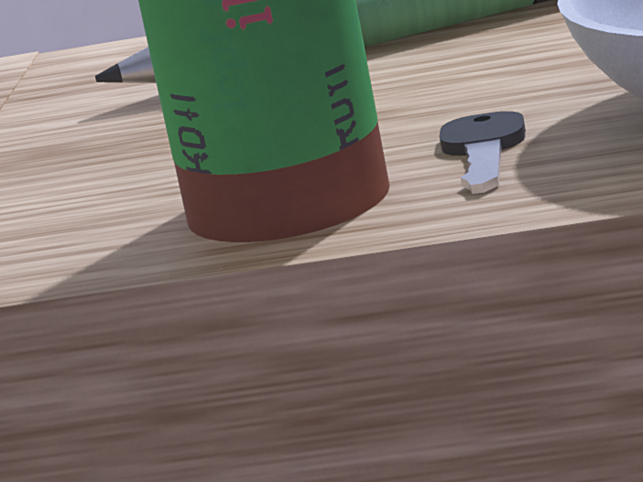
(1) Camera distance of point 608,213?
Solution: 45.2 cm.
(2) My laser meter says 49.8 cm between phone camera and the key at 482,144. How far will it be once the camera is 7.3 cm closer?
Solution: 42.5 cm.
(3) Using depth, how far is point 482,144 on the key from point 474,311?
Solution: 5.2 cm.
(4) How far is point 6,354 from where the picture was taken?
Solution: 47 cm.
